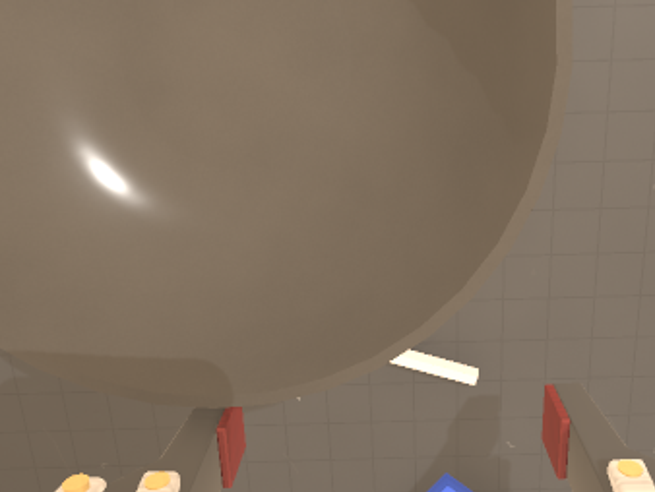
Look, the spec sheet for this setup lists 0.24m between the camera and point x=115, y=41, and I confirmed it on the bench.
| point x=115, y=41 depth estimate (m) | 0.24 |
